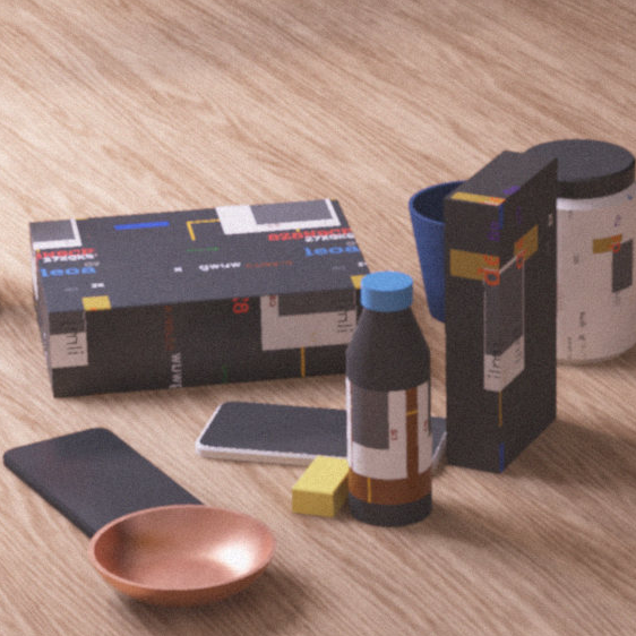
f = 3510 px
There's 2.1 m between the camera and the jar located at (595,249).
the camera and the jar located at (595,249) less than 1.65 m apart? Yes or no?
No
